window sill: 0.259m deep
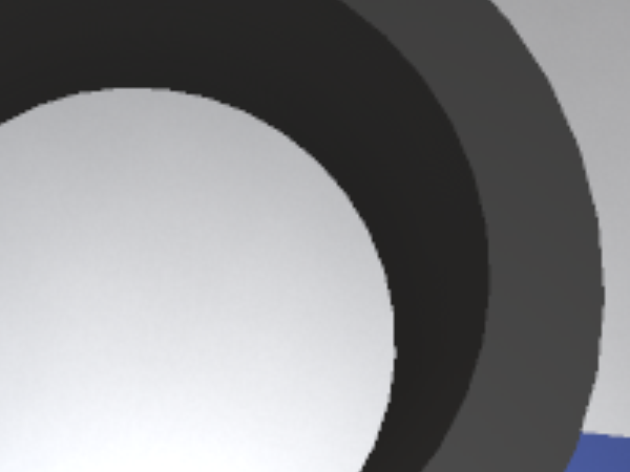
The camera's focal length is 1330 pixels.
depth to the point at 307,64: 0.18m
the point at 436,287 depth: 0.177m
